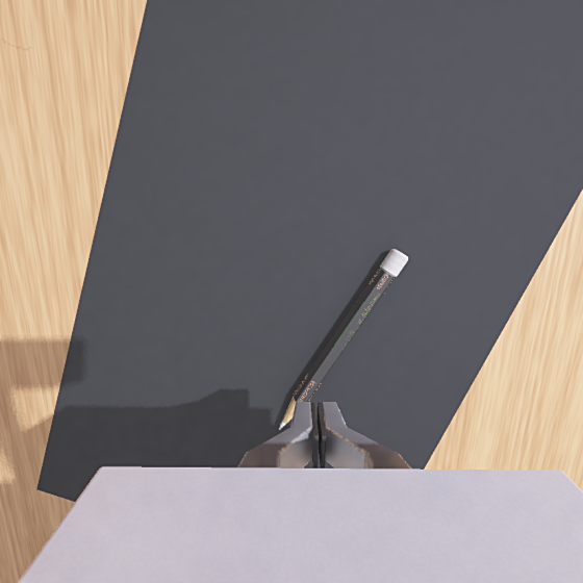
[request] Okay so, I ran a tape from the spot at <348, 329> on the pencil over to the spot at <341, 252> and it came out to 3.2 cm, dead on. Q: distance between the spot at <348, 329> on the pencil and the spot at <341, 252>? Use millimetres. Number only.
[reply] 32
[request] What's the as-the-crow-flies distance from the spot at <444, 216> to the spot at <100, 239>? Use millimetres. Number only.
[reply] 141
